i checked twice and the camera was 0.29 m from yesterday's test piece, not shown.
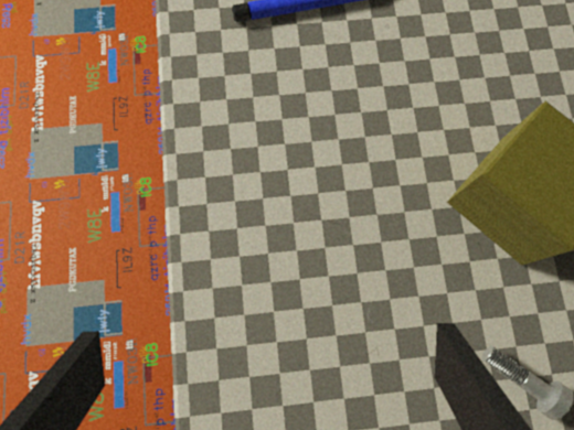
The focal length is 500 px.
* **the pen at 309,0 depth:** 0.256 m
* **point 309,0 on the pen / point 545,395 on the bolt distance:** 0.213 m
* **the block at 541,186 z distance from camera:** 0.196 m
